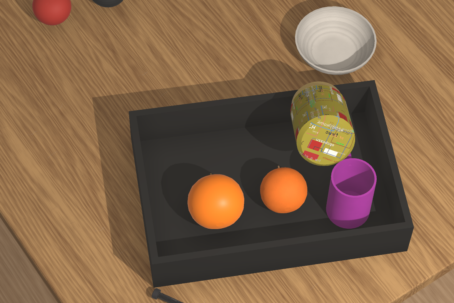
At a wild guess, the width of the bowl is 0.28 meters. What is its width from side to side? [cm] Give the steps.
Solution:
Distance from the camera ≈ 216.9 cm
Endpoints: (295, 40), (376, 40)
Size in pixels = 376 - 295 = 81 px
Focal length ≈ 1350 px
Real size = distance from the camera · size in pixels / focal length = 216.9 · 81 / 1350 = 13.0 cm
